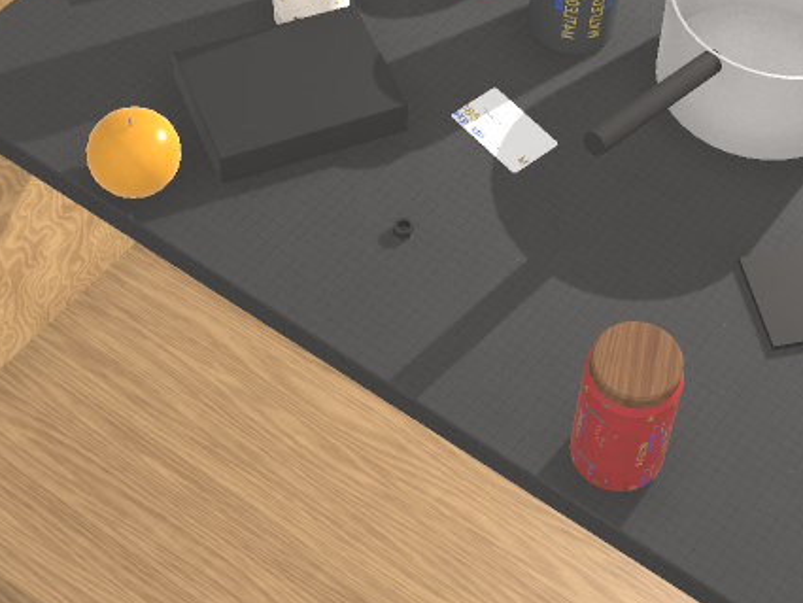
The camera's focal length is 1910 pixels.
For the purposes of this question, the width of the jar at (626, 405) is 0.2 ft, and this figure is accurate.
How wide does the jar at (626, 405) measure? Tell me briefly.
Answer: Width-wise, the jar at (626, 405) comes in at 0.2 ft.
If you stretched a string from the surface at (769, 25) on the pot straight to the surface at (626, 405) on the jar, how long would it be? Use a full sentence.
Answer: Measured in 3D, the distance from the surface at (769, 25) on the pot to the surface at (626, 405) on the jar is 1.6 ft.
